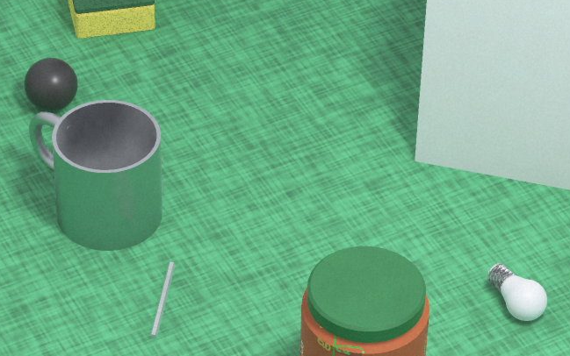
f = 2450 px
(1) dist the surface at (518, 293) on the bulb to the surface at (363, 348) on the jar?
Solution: 19 cm.
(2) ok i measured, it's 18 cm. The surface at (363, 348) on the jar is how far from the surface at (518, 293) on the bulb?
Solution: 18 cm.
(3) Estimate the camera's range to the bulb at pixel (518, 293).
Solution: 166 cm.
